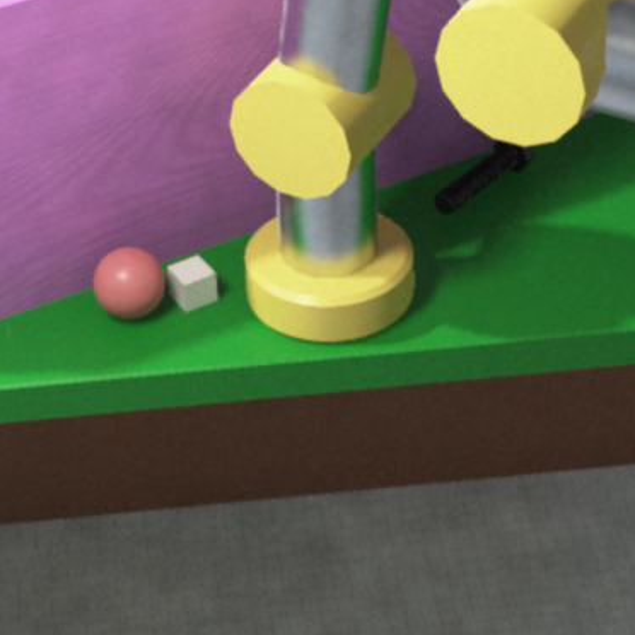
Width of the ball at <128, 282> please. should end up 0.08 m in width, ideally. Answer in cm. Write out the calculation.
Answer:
Depth ~ 144.0 cm
Opposite edges: (94, 283), (164, 283)
Apparent size = 164 - 94 = 70 px
Focal length ~ 2340 px
True size = depth * apparent size / focal length = 144.0 * 70 / 2340 = 4.3 cm
